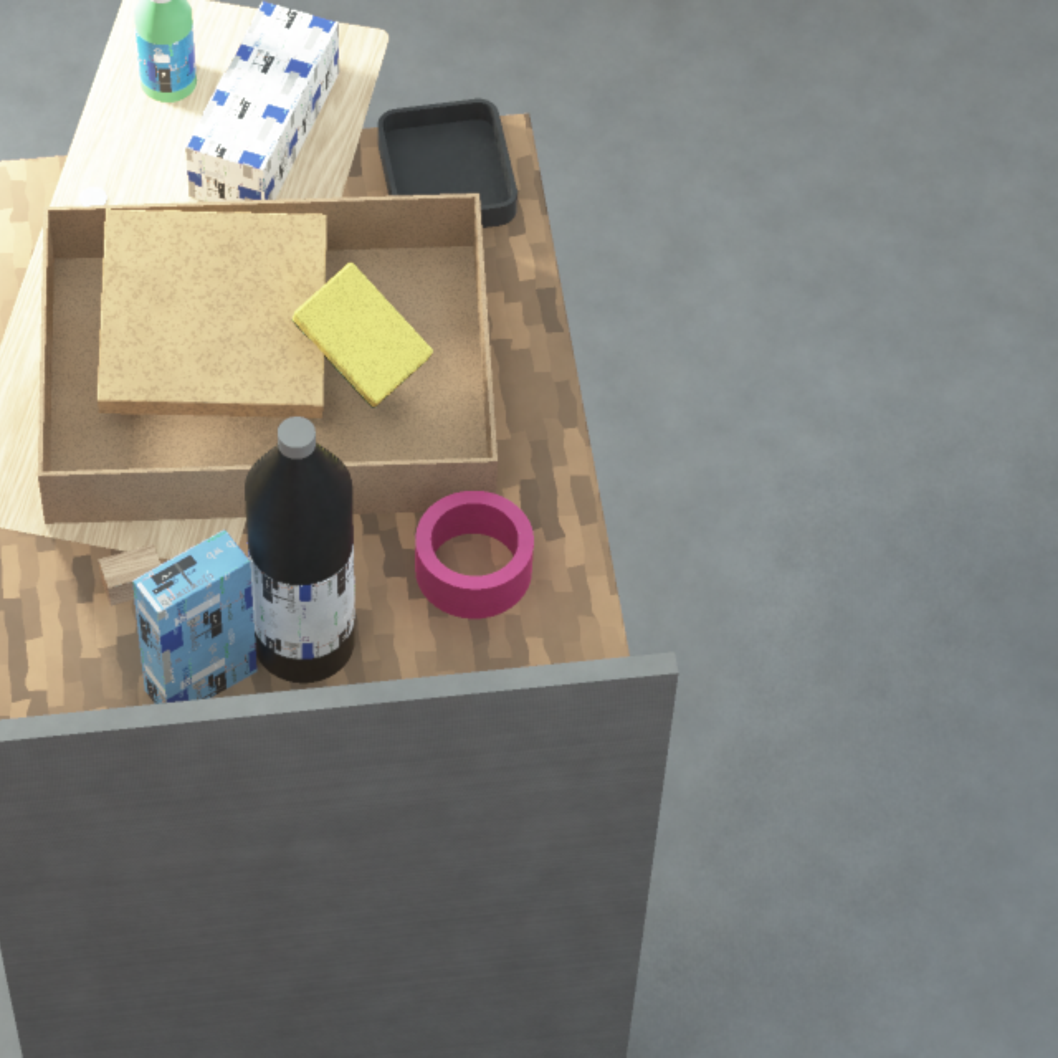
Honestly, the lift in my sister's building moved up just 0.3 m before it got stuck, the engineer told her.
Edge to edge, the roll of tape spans 0.1 m.
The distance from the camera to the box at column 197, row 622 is 2.8 m.
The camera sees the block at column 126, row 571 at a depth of 3 m.
